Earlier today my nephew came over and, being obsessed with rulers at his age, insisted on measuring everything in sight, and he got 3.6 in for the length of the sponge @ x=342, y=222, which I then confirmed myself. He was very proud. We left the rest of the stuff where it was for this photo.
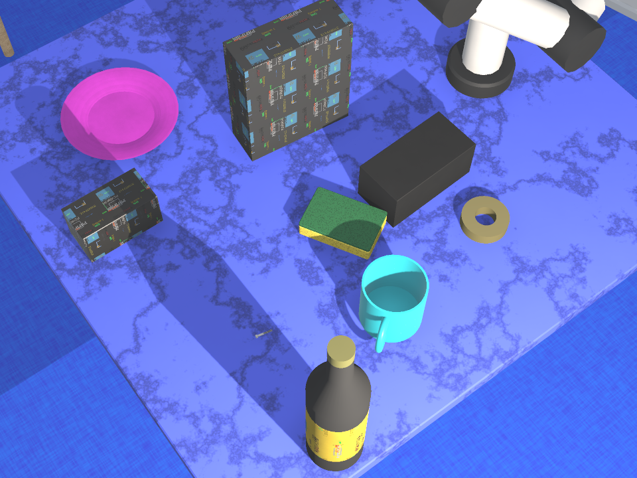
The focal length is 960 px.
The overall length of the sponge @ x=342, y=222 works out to 3.6 in.
